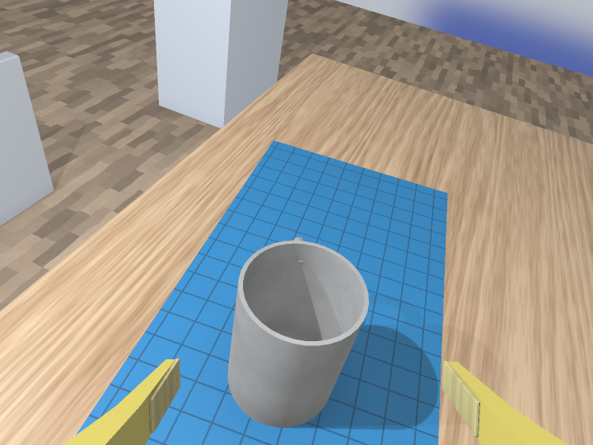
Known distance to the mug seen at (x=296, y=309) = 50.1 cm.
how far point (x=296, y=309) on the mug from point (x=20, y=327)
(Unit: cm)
I get 30.6 cm.
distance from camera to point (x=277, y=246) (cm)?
Depth: 42.5 cm.
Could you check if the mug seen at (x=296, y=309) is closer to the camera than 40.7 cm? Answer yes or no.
No
